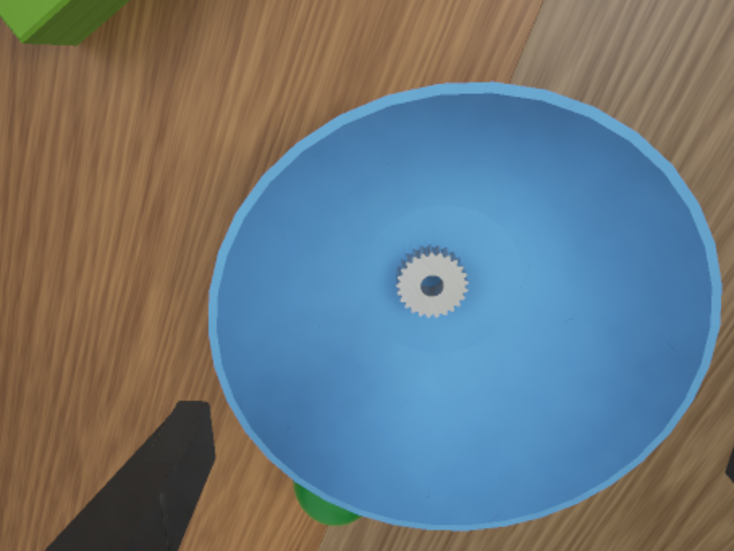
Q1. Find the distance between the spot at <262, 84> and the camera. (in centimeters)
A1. About 20.7 cm.

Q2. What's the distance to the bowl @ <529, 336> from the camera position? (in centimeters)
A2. About 23.7 cm.

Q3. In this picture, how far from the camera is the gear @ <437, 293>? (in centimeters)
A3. About 22.5 cm.

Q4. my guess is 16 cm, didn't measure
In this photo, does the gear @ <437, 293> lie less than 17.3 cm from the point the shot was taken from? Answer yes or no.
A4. No.

